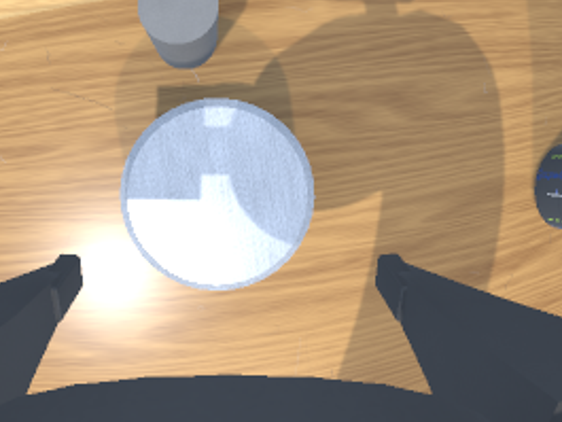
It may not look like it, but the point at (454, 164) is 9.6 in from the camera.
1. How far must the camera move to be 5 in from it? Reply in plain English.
It works out to 4.6 in.
